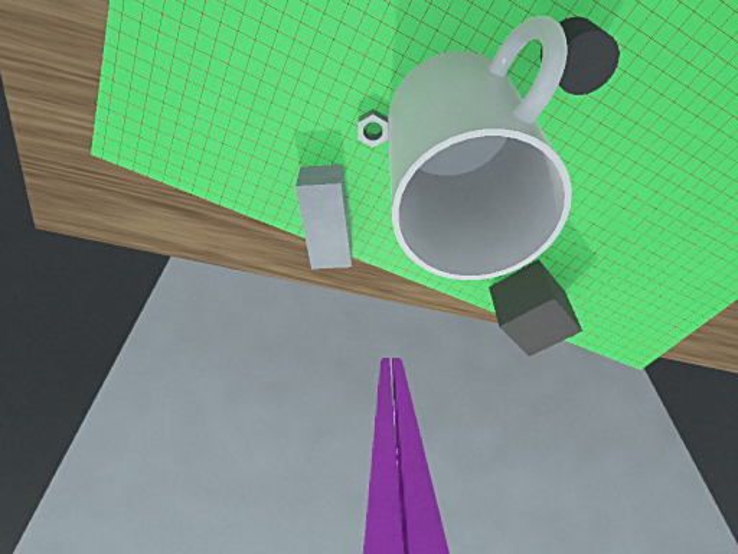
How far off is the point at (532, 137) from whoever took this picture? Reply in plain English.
Looks like 203mm.
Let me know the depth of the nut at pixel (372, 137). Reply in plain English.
316mm, roughly.
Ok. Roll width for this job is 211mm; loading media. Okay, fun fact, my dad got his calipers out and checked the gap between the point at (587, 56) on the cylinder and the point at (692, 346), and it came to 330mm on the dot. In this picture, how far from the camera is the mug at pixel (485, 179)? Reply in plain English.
317mm.
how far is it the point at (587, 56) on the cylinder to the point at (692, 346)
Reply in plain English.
From what you told me, 330mm.
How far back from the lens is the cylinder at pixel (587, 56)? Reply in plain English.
258mm.
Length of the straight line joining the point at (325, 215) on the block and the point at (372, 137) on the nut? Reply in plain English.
Straight line: 61mm.
